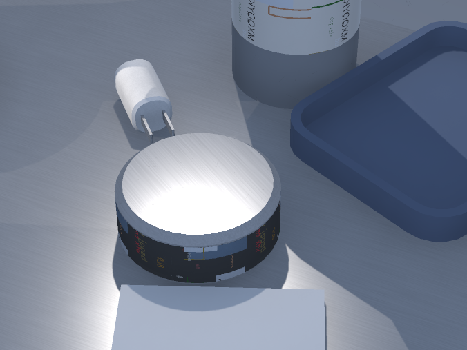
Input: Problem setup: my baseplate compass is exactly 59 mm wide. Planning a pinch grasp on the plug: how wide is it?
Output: 25 mm.
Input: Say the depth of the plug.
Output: 695 mm.
